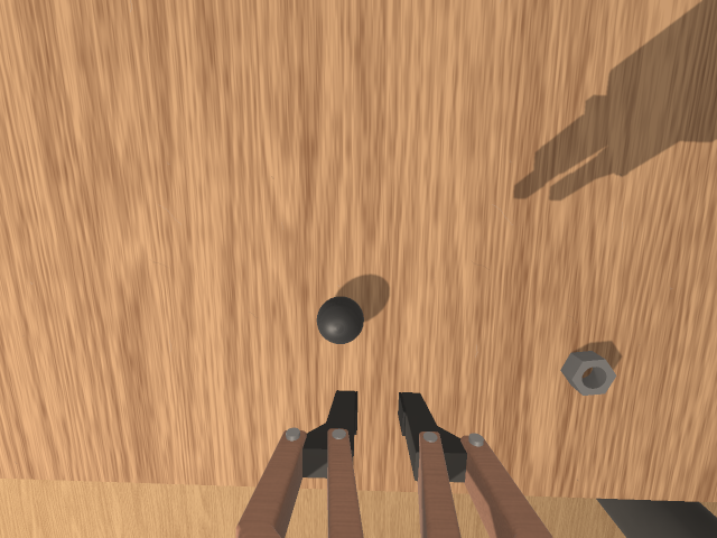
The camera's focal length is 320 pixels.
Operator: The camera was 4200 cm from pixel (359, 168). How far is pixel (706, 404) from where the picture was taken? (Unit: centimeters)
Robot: 28.7 cm
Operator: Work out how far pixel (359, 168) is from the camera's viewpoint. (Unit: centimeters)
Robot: It looks closer to 26.2 cm, so I'd double-check that 4200 cm.
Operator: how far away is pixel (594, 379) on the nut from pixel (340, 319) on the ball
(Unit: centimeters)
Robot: 23.3 cm
